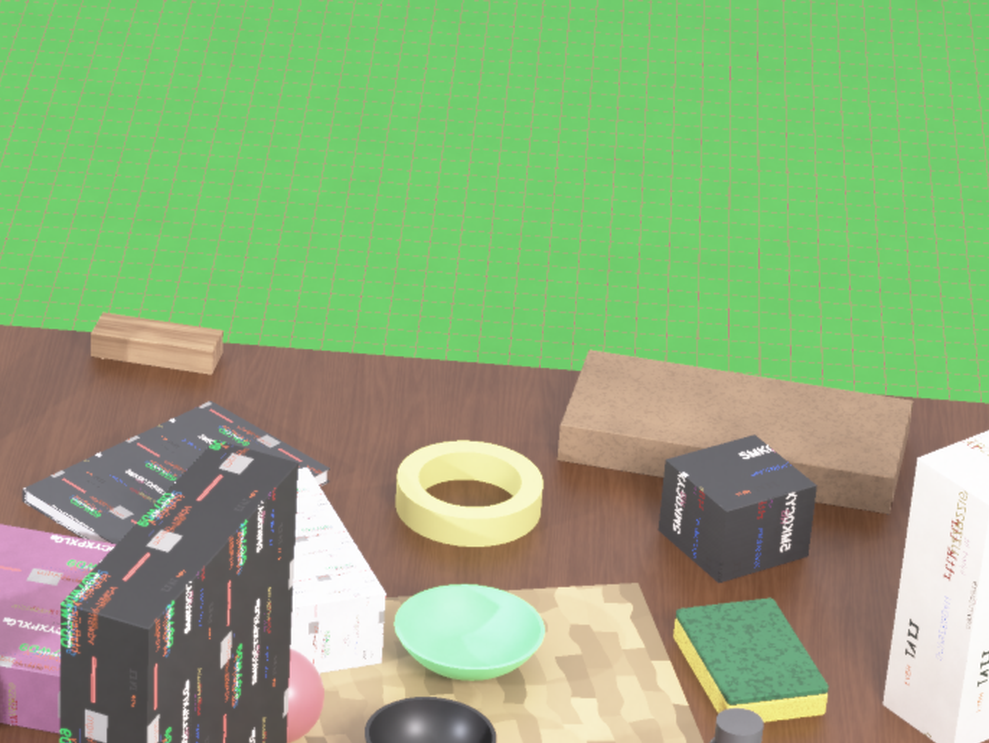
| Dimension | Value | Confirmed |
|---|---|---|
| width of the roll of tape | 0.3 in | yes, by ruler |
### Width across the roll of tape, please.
It looks closer to 0.3 ft, so I'd double-check that 0.3 in.

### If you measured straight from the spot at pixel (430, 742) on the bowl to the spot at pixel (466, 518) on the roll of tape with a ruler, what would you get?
around 0.8 ft

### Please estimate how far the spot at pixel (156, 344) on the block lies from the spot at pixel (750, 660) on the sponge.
around 1.9 ft

